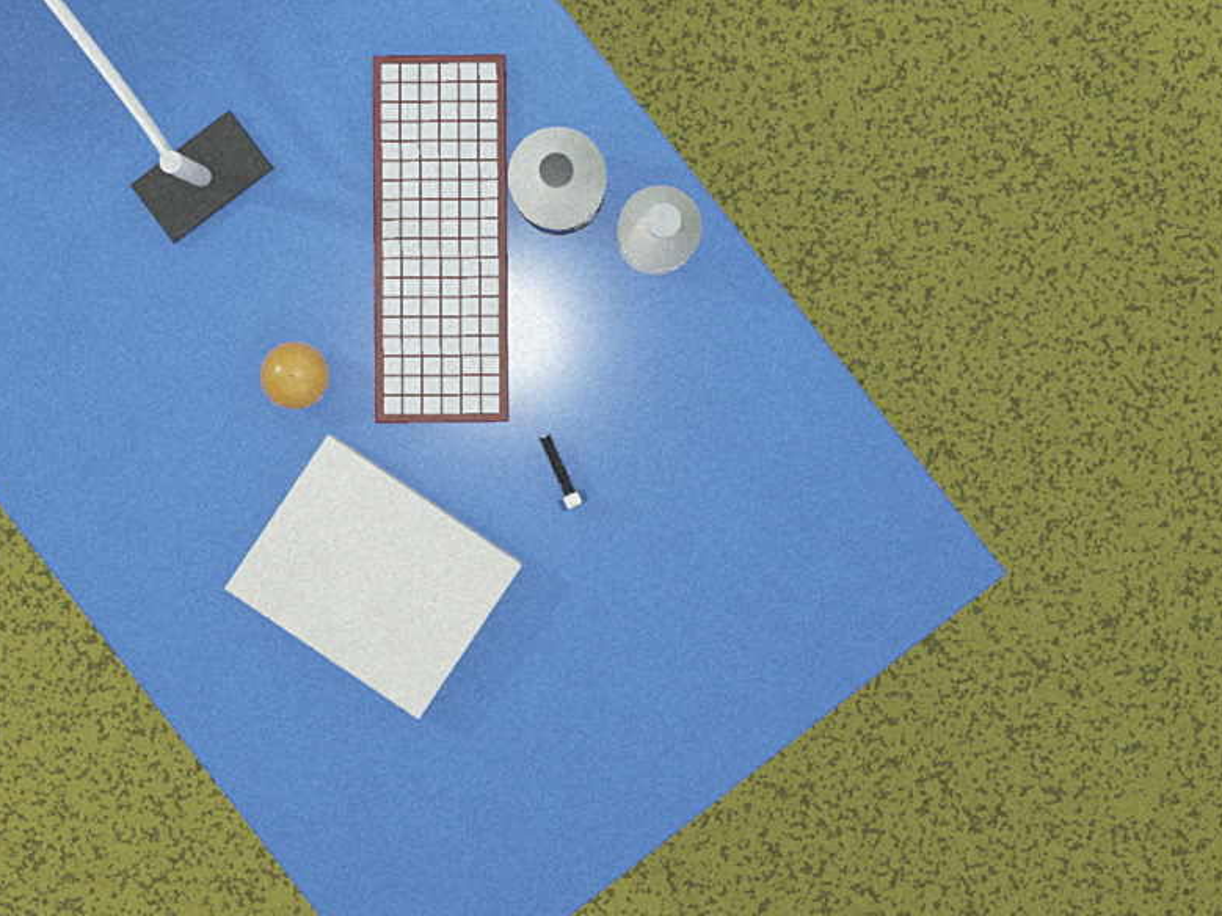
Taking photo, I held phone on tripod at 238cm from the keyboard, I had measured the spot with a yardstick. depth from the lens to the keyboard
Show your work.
Depth ≈ 238.0 cm (your figure)
No estimate is needed, so the answer is 238.0 cm.
